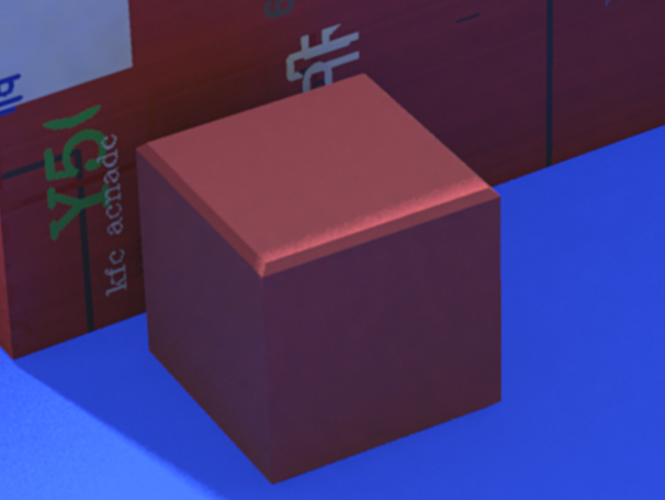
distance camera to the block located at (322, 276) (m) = 0.656
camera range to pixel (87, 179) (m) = 0.696
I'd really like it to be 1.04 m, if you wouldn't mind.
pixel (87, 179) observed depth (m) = 0.696
